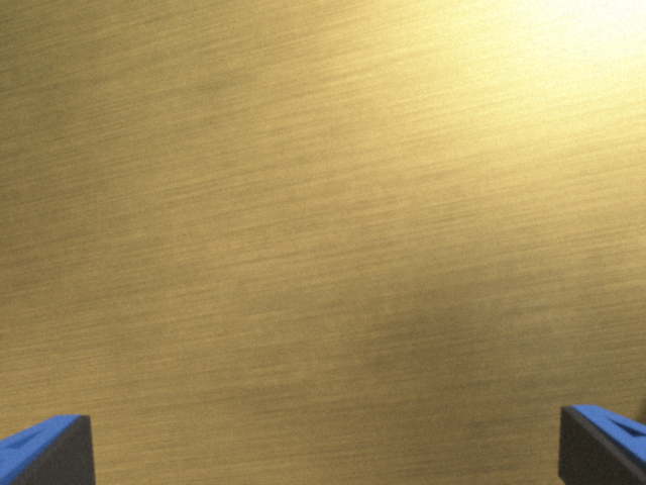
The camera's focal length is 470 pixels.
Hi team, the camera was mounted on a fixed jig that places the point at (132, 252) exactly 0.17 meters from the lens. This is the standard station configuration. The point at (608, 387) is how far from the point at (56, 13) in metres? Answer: 0.233
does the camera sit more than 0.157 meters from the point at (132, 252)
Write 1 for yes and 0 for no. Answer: 1
